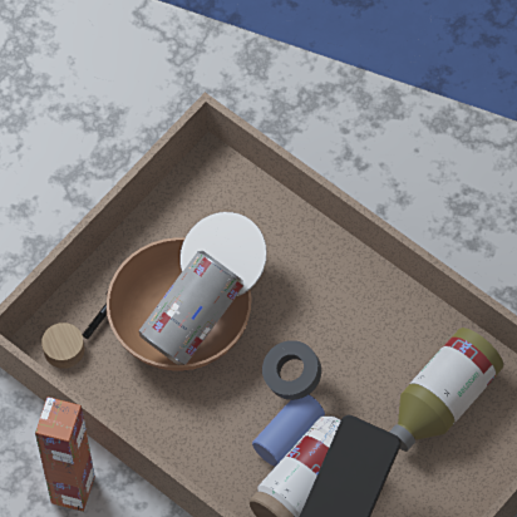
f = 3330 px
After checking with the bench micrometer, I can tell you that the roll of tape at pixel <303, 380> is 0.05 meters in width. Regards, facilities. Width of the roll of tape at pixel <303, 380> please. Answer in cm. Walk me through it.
Real size: about 5.0 cm (your figure)
No estimate is needed, so the answer is 5.0 cm.
